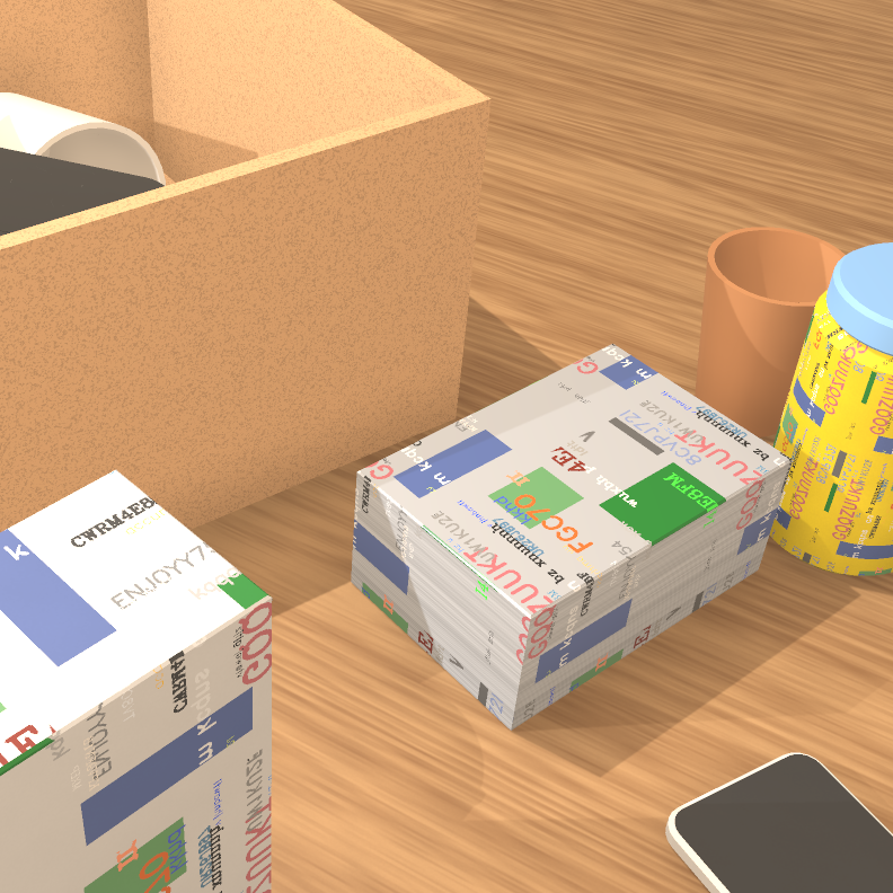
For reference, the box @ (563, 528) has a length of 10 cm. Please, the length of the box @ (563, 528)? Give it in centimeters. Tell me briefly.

The span of the box @ (563, 528) along its longest direction is 10 cm.

